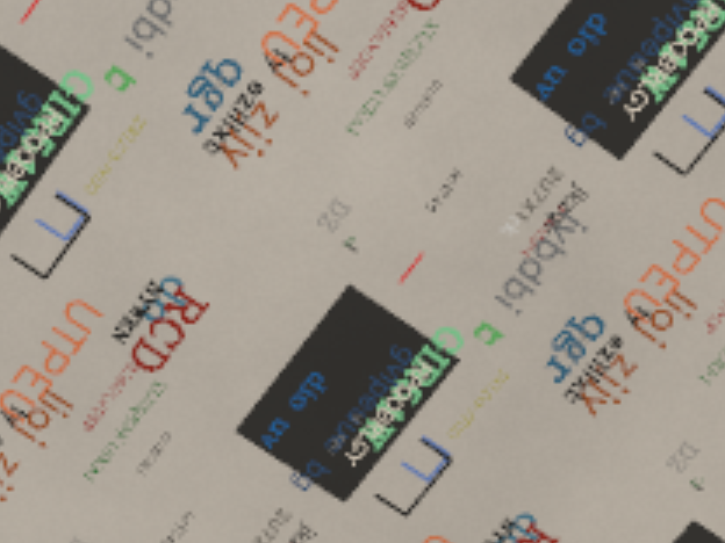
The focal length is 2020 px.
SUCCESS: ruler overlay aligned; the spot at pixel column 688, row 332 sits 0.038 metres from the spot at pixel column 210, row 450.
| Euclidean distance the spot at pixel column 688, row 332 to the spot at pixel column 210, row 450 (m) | 0.038 |
